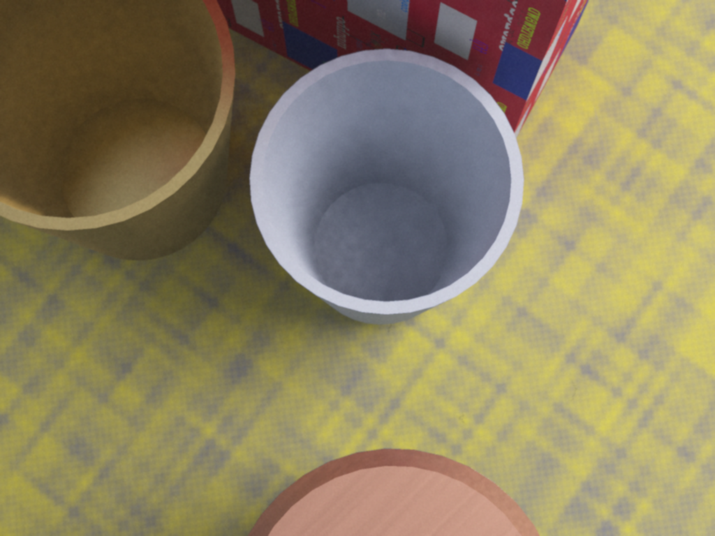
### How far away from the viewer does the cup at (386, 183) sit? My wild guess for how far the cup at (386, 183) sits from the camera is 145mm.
About 404mm from the camera.

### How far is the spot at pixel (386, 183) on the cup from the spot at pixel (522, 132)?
Approximately 48mm.

